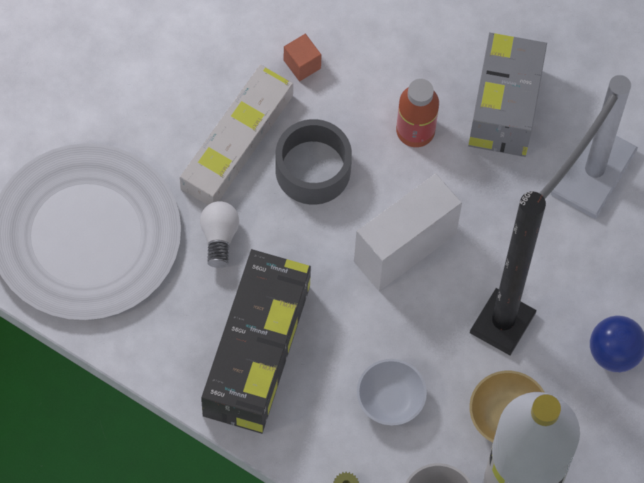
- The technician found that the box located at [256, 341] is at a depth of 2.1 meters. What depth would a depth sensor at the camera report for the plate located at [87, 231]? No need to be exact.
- 2.2 meters
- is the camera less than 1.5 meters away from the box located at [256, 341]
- No
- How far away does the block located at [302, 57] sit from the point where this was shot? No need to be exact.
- 2.2 meters
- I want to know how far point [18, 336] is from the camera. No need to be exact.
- 2.8 meters
